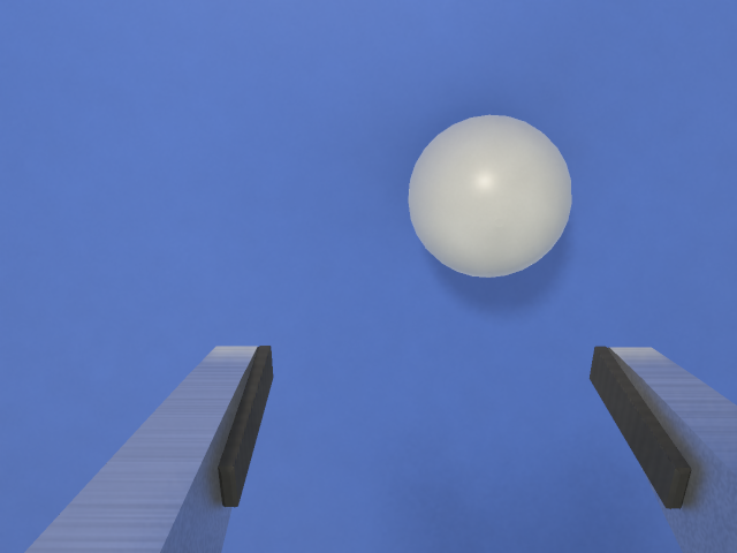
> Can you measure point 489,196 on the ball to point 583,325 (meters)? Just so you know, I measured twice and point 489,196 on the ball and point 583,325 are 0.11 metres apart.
0.11 metres
